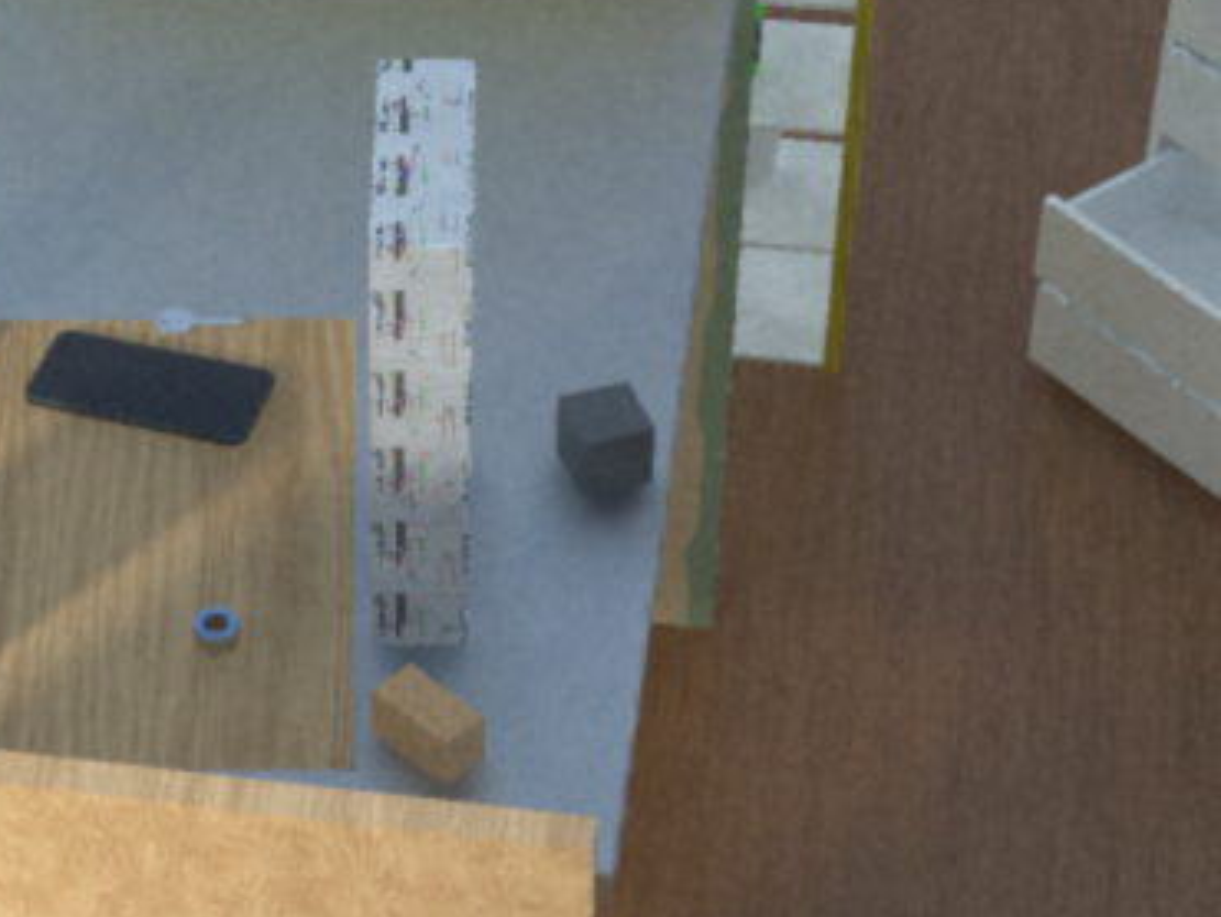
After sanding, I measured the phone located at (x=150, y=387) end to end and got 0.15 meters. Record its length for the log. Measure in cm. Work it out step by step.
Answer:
Actual size ≈ 15.0 cm (as stated)
There's nothing to calculate: the length is 15.0 cm.
